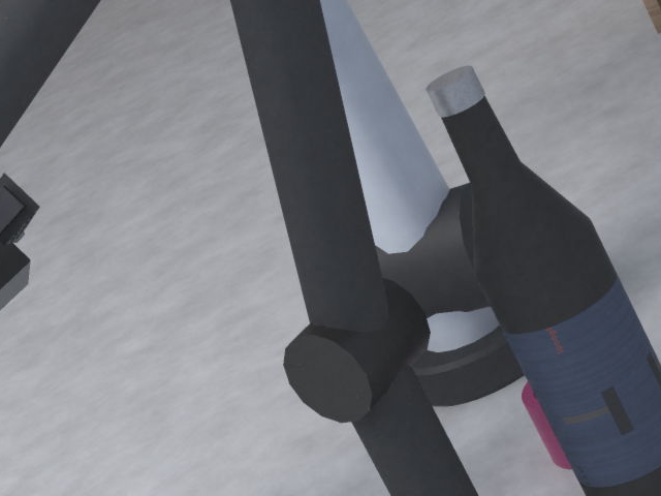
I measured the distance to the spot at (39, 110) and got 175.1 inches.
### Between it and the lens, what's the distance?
175.1 inches

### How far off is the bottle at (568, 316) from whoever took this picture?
roughly 62.7 inches

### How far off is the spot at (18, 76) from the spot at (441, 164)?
roughly 53.5 inches

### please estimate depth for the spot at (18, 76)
roughly 57.7 inches

